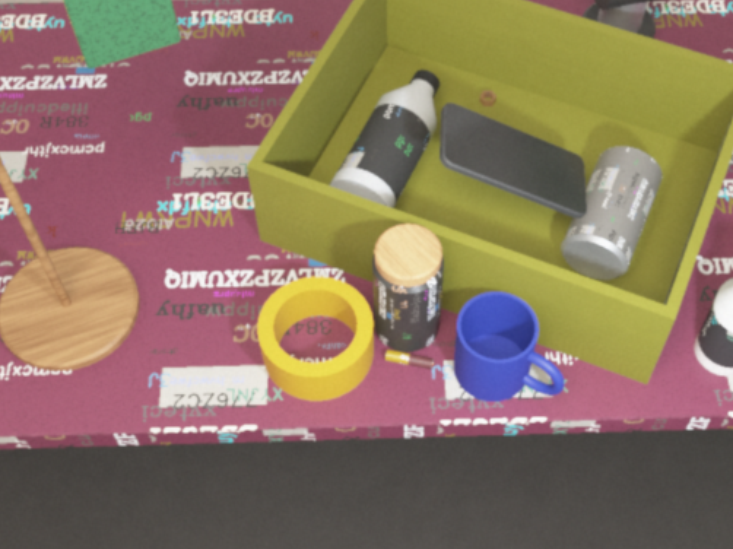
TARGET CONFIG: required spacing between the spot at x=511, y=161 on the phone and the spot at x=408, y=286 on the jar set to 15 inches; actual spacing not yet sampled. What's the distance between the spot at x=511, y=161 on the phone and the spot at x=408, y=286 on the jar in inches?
Roughly 6.8 inches.
